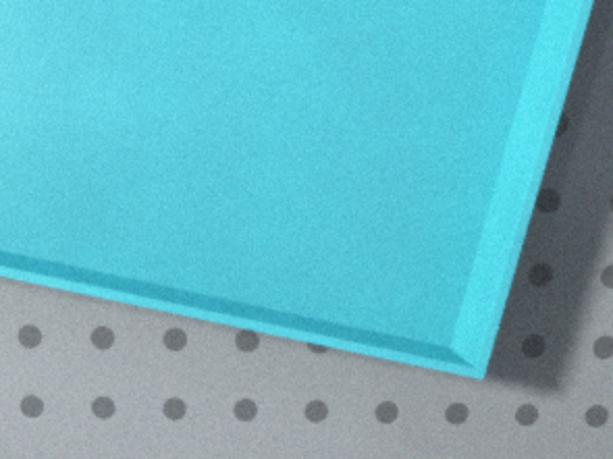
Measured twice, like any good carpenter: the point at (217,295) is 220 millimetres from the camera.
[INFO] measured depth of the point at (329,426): 228 millimetres.
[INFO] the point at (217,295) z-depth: 220 millimetres.
